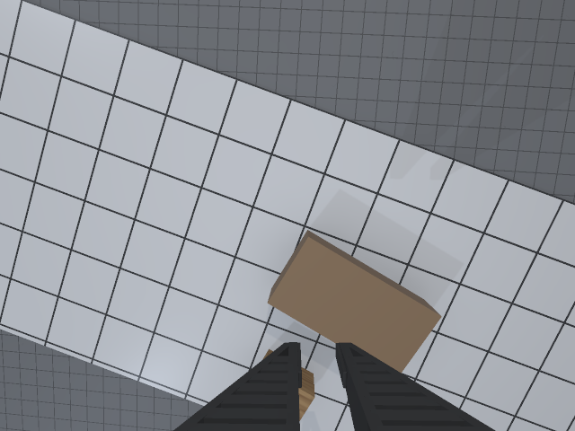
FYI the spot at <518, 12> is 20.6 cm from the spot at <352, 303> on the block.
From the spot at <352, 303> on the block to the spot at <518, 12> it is 20.6 cm.
